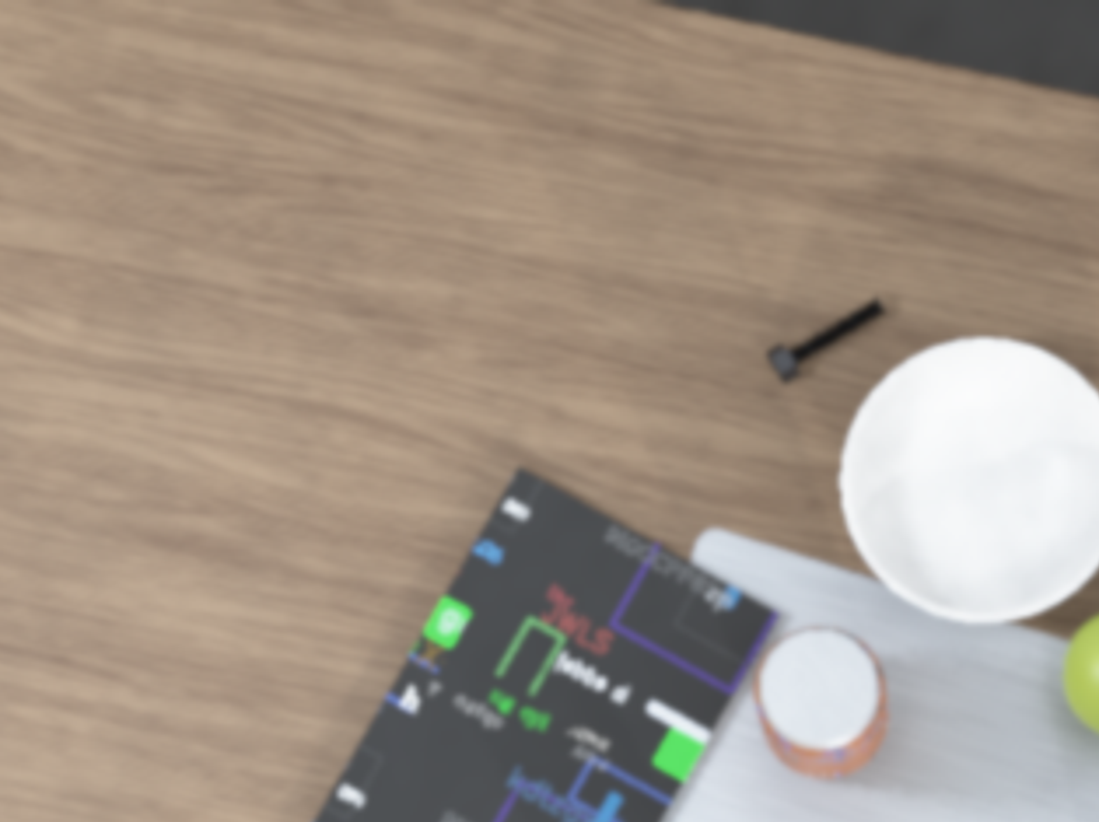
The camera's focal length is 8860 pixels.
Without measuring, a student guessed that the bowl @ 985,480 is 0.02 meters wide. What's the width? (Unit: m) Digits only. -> 0.15
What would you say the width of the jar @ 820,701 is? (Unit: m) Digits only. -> 0.07
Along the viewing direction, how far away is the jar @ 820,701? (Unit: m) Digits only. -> 4.7
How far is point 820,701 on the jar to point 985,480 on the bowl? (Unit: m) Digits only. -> 0.22
